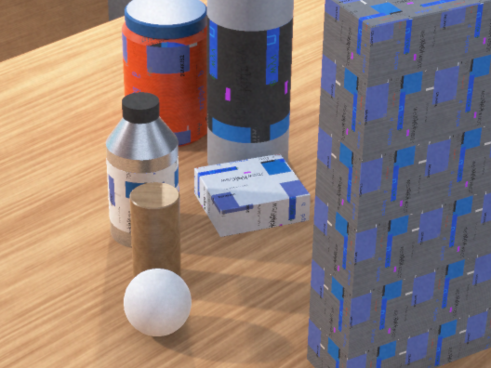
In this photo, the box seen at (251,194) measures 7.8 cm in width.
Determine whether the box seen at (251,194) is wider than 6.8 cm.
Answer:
yes
